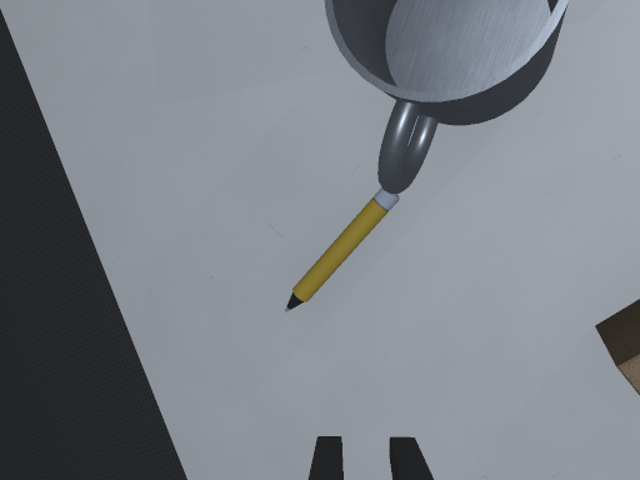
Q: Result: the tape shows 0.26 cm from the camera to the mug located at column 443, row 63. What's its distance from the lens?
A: 0.26 cm can't be right. It looks like about 0.26 m.
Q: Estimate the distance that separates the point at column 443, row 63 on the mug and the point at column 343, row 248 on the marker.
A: 0.105 m
